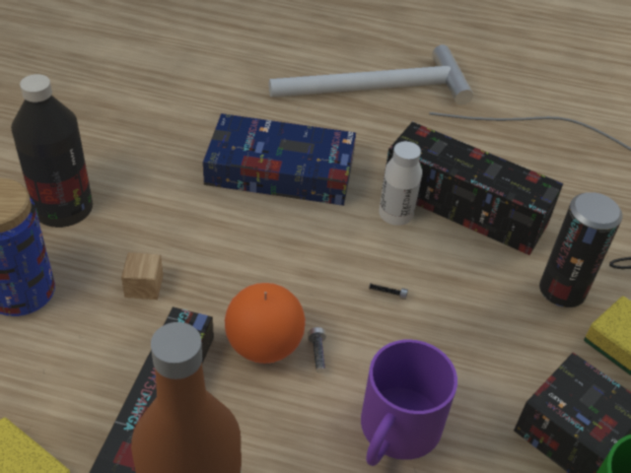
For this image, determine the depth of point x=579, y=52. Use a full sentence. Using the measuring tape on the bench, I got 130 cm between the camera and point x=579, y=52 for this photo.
The distance between the lens and point x=579, y=52 is 130 cm.
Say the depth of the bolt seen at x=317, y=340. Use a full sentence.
In camera coordinates, the bolt seen at x=317, y=340 has a depth of 87.3 cm.
